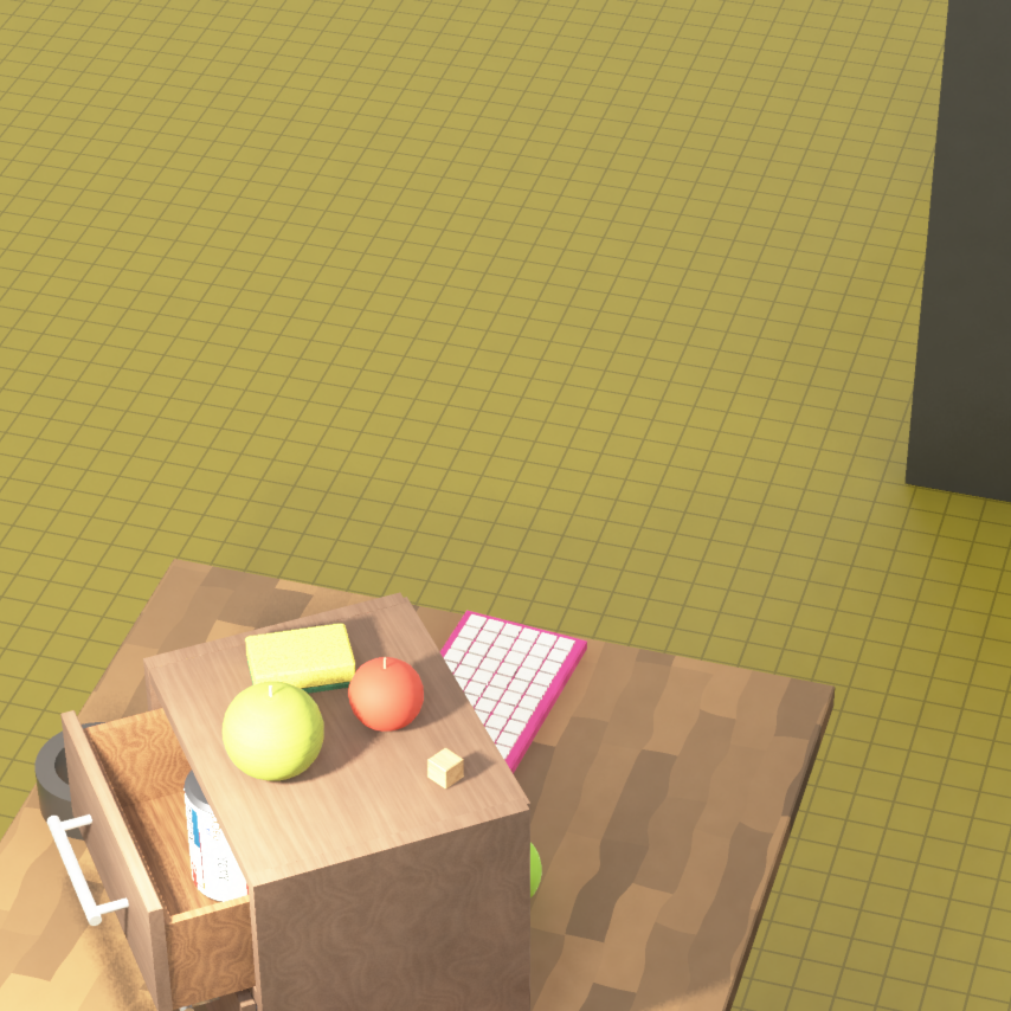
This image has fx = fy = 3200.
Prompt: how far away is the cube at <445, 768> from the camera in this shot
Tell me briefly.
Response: About 2.6 m from the camera.

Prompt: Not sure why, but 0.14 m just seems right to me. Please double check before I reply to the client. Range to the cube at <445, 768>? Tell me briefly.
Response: The cube at <445, 768> sits about 2.6 m away.

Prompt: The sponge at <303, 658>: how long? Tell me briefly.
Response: Somewhere around 0.09 m.

